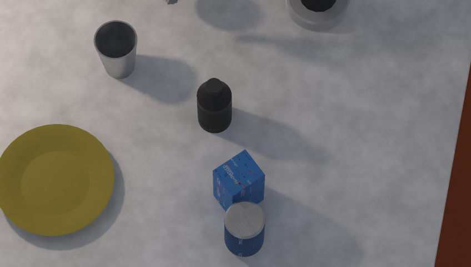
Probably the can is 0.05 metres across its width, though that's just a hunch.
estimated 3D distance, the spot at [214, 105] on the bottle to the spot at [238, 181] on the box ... 0.16 metres
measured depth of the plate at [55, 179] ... 2.68 metres
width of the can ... 0.07 metres
